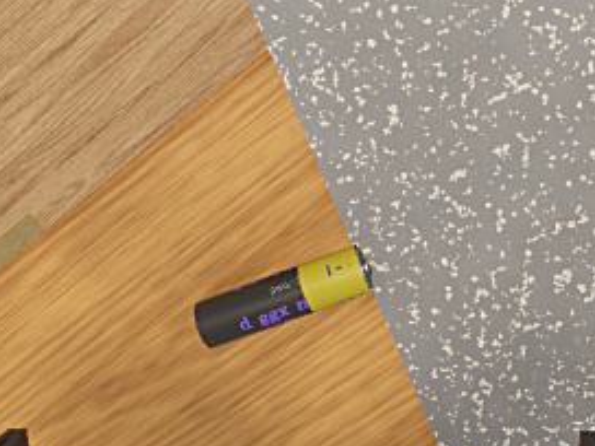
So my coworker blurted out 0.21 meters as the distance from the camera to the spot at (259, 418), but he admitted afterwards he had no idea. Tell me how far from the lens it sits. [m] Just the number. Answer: 0.243
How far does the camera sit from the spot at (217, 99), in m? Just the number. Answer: 0.209
